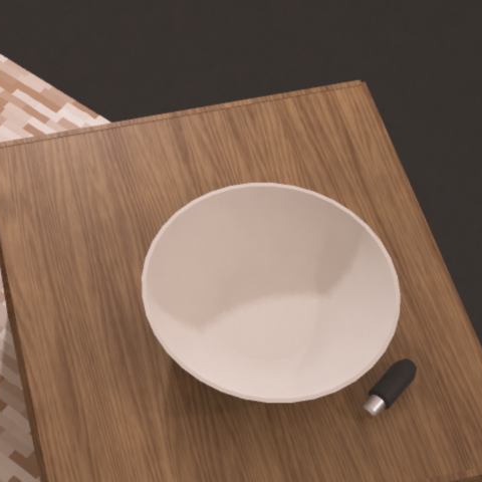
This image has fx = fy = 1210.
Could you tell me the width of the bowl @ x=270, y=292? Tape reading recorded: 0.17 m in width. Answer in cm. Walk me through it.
Real size = 17.0 cm (as stated)
There's nothing to calculate: the width is 17.0 cm.
